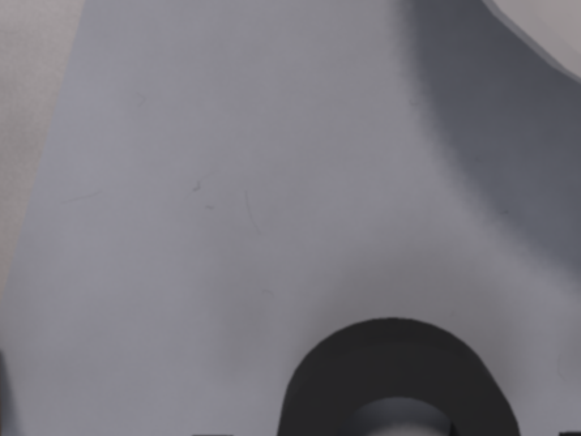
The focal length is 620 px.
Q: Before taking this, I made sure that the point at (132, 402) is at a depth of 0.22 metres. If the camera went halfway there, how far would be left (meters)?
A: 0.11 metres
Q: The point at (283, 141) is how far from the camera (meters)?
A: around 0.2 metres
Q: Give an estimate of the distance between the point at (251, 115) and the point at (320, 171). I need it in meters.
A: around 0.03 metres
